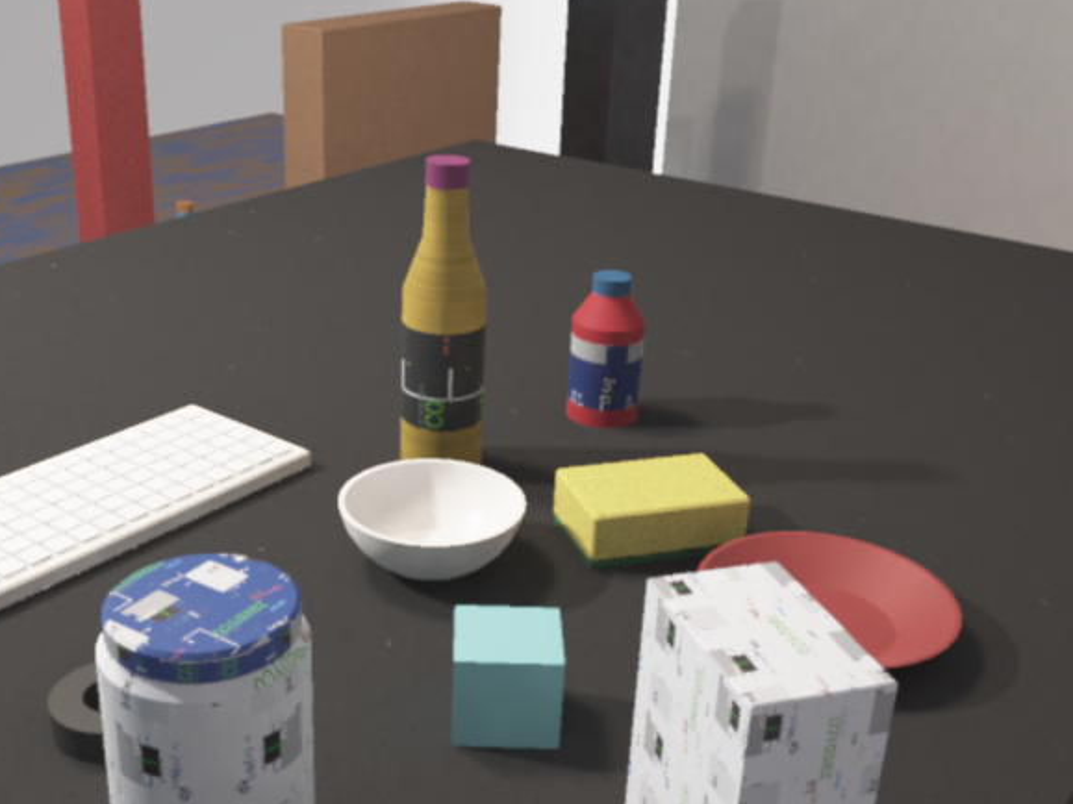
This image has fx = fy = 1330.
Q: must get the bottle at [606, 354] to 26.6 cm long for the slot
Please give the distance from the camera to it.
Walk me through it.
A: True size ≈ 12.5 cm
Opposite edges: (601, 427), (612, 272)
Size in pixels = √((612 − 601)² + (427 − 272)²) = 155 px
Depth = focal length × true size / size in pixels = 1330 × 12.5 / 155 = 107.3 cm
